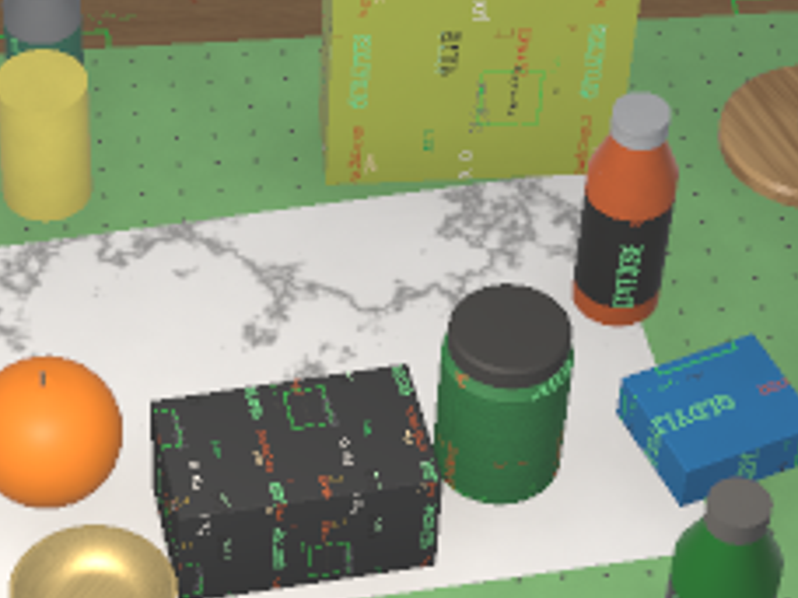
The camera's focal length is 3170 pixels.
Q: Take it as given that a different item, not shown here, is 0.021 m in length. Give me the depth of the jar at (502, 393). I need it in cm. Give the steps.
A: True size ≈ 11.7 cm
Edge pixels: (491, 502), (515, 283)
Size in pixels = √((515 - 491)² + (502 - 283)²) = 220 px
Distance = focal length · true size / size in pixels = 3170 · 11.7 / 220 = 168.6 cm
